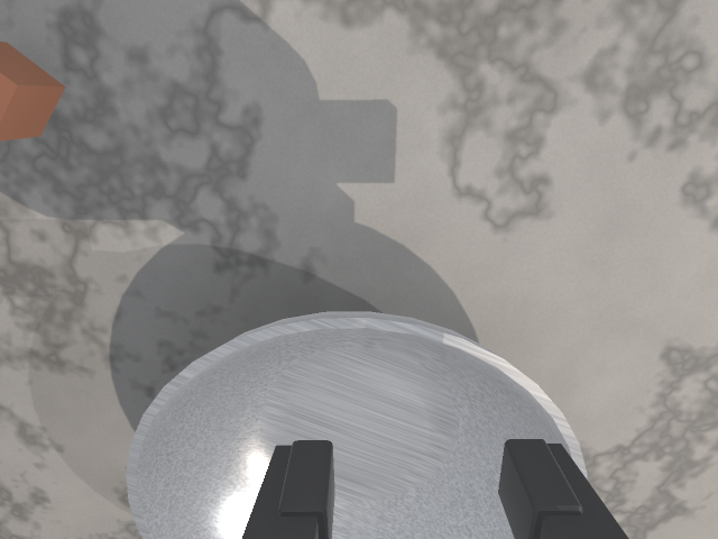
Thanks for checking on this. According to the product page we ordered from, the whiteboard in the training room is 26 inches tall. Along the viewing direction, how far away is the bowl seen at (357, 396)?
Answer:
6.4 inches from the camera.
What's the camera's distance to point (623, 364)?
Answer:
About 6.2 inches.
